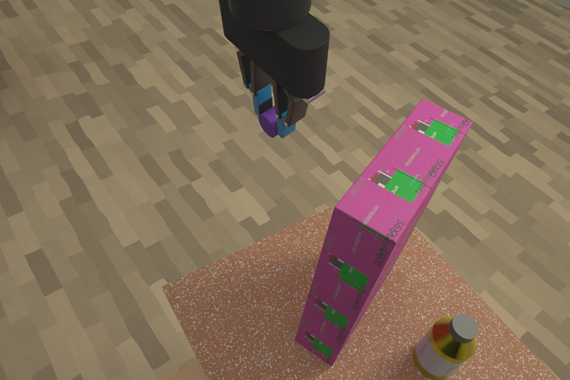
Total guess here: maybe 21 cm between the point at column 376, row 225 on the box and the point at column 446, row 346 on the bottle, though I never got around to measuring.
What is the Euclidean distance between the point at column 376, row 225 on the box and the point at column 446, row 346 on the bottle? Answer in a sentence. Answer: As the crow flies, the point at column 376, row 225 on the box to the point at column 446, row 346 on the bottle is 24.5 cm.
